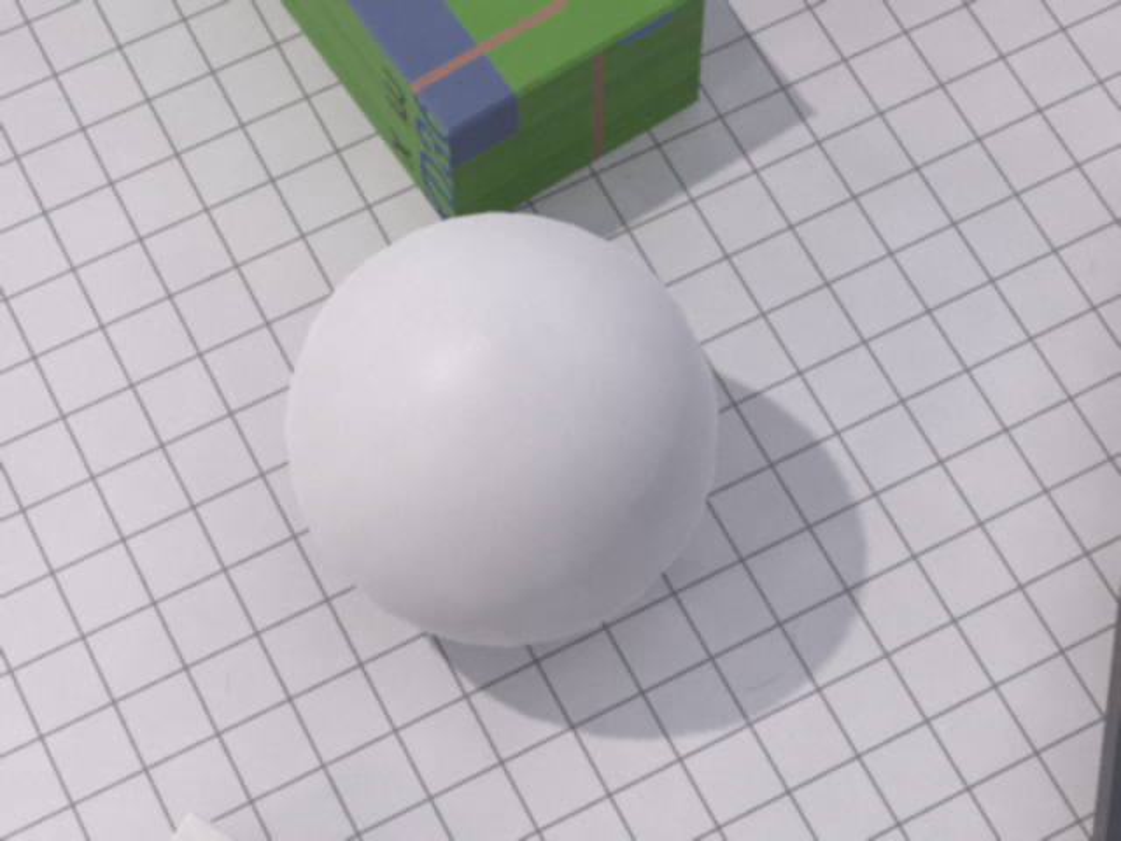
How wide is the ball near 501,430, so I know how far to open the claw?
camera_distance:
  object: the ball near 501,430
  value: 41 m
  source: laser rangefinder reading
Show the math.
41 m can't be right, so I'll go by the picture.
Distance from the camera ≈ 41.1 cm
Edges: (286, 416), (716, 442)
Size in the image = √((716 - 286)² + (442 - 416)²) = 431 px
Focal length ≈ 2730 px
Physical size = distance from the camera × size in the image / focal length = 41.1 × 431 / 2730 = 6.5 cm
